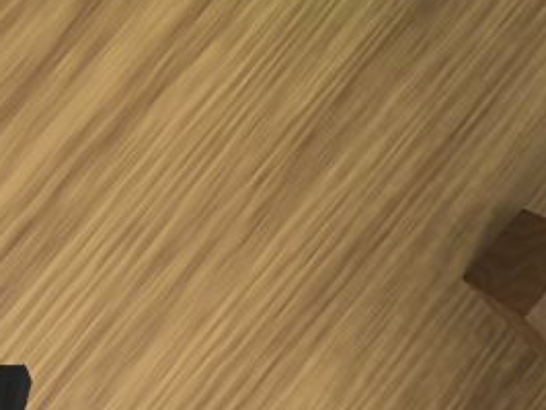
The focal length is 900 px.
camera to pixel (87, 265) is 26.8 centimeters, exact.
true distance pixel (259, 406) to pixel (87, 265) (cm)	7.3
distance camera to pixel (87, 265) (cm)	26.8
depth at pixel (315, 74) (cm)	27.3
